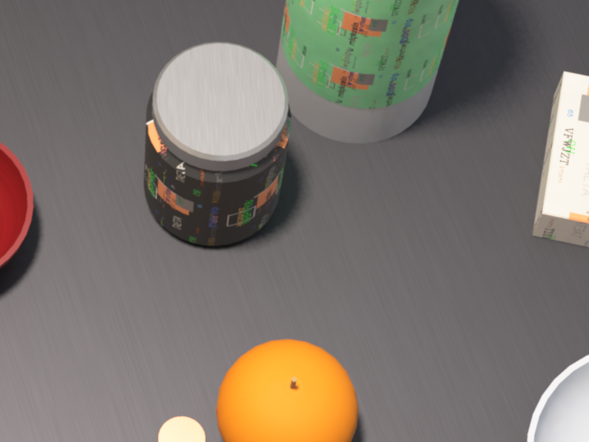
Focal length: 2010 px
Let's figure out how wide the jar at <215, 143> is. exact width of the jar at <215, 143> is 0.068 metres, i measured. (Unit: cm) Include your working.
Real span = 6.8 cm (as stated)
So the width is 6.8 cm.
